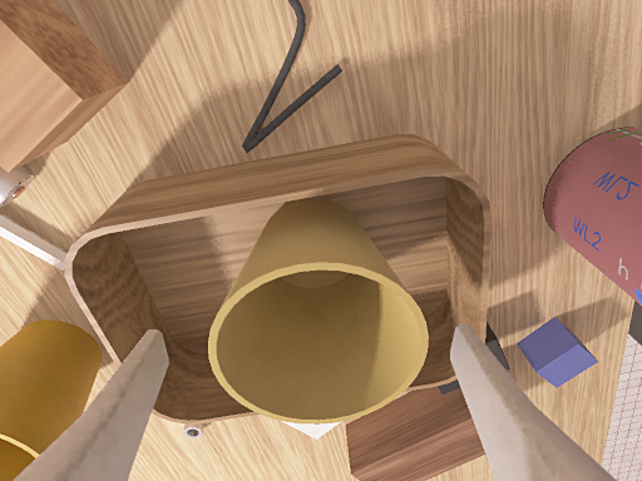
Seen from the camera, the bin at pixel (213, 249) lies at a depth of 22 cm.
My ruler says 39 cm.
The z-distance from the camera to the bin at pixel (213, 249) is 39 cm.
